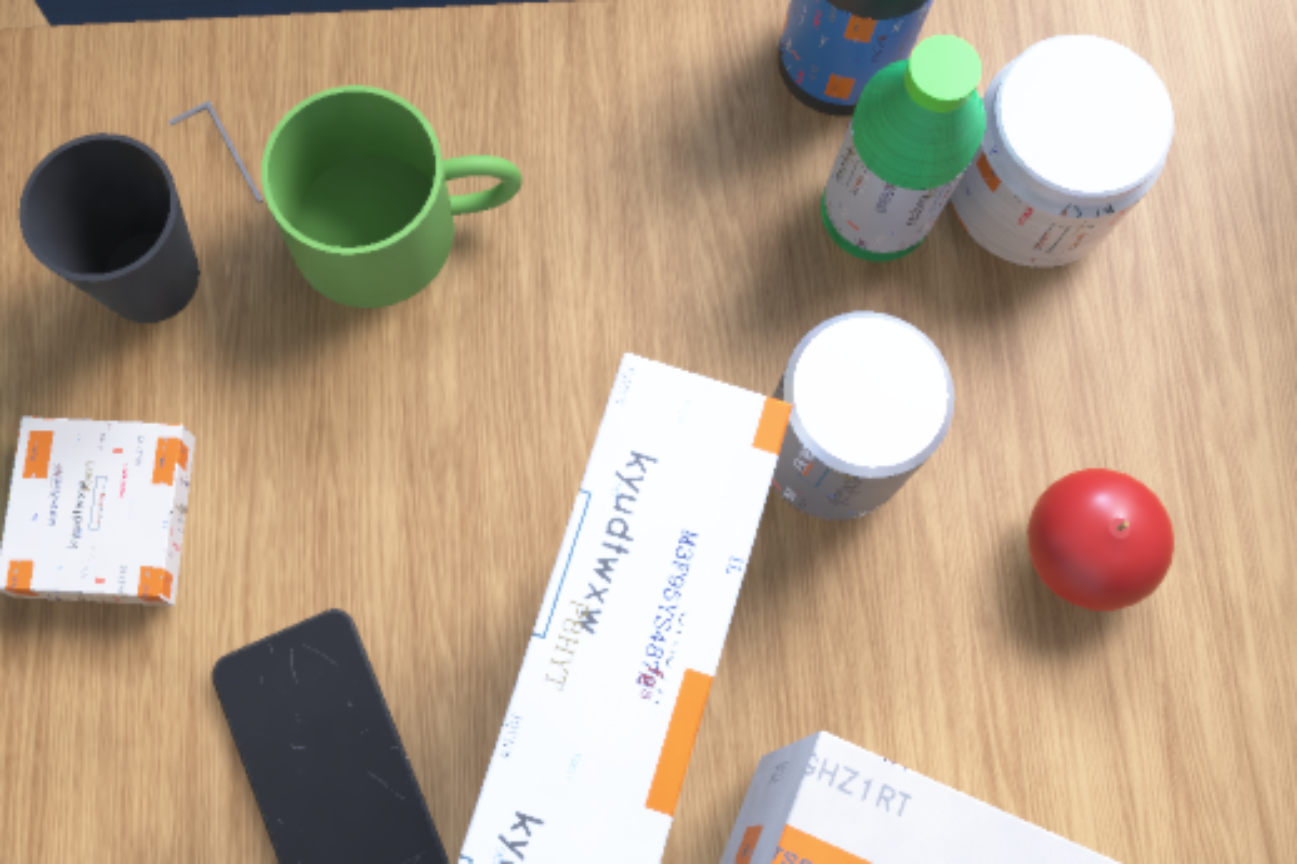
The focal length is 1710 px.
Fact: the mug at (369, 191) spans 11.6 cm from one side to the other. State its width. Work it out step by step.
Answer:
True size ~ 11.6 cm, as given
There's nothing to calculate: the width is 11.6 cm.
